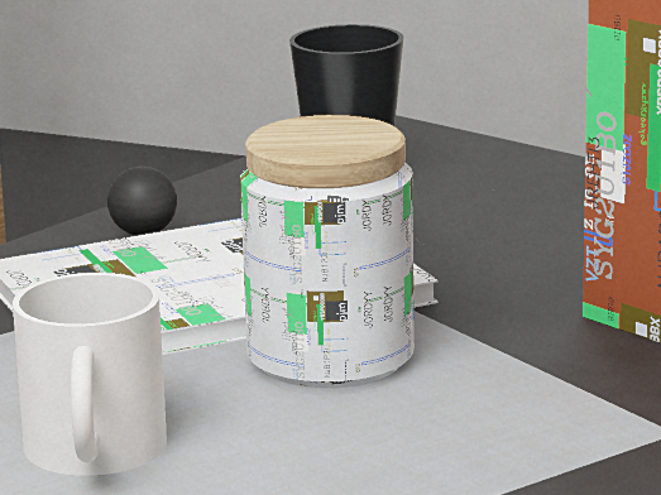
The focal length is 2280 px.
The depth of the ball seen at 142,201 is 137.1 centimeters.
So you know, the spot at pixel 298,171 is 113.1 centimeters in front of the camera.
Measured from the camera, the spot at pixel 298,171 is 113.1 centimeters away.
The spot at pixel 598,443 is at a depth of 110.3 centimeters.
